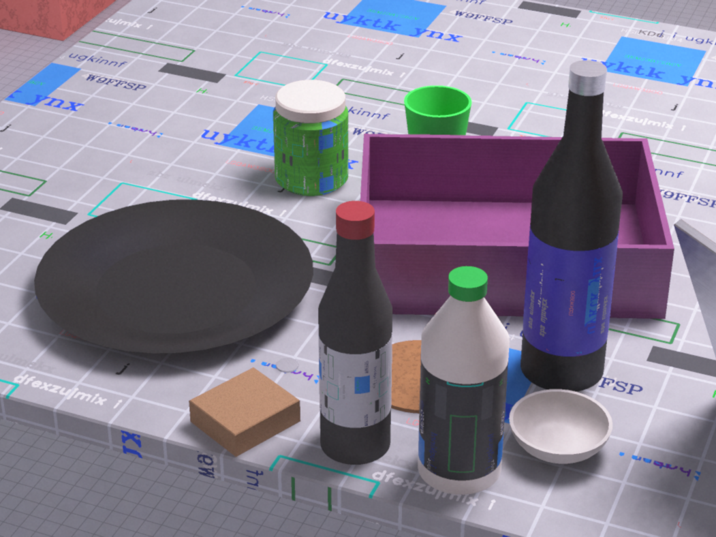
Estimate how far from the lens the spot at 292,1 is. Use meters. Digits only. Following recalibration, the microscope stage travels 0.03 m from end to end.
2.13

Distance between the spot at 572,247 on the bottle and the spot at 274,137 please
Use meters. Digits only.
0.46

